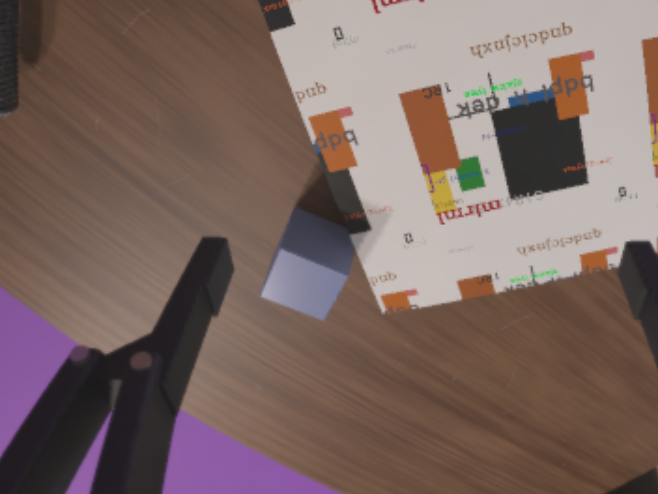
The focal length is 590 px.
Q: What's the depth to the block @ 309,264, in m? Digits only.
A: 0.26
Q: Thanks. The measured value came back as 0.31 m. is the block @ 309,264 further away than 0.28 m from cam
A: Yep.
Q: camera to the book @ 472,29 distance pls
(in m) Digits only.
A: 0.24
